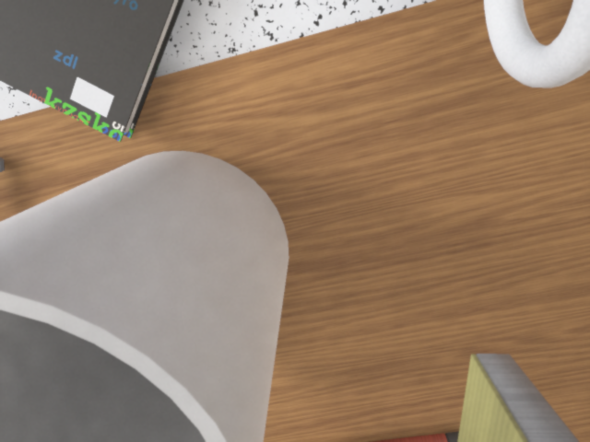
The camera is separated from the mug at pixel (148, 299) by 7 cm.
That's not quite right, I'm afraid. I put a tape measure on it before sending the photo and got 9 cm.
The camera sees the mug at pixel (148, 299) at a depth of 9 cm.
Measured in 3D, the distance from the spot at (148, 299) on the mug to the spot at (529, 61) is 13 cm.
